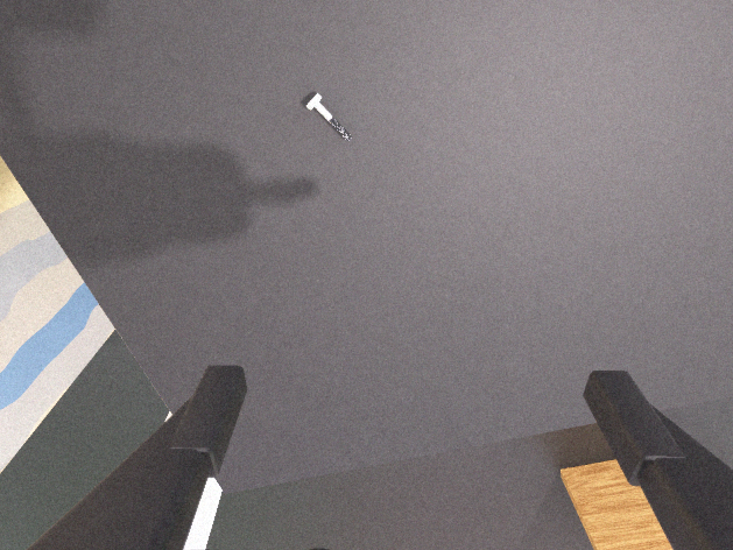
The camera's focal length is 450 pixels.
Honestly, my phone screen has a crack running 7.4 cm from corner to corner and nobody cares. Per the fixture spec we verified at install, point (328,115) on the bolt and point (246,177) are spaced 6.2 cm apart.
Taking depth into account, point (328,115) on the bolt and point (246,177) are 6.2 cm apart.
